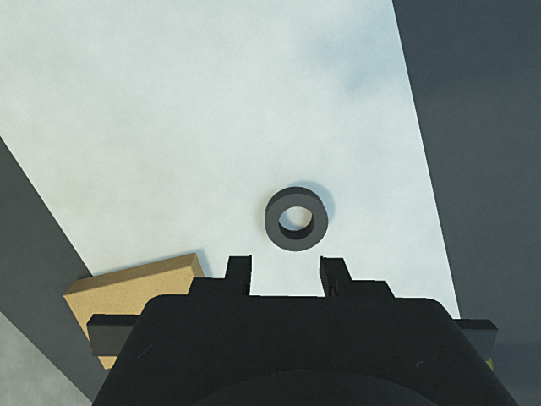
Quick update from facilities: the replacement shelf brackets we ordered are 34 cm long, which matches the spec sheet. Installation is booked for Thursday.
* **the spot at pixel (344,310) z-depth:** 10 cm
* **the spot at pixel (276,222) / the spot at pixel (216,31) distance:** 16 cm
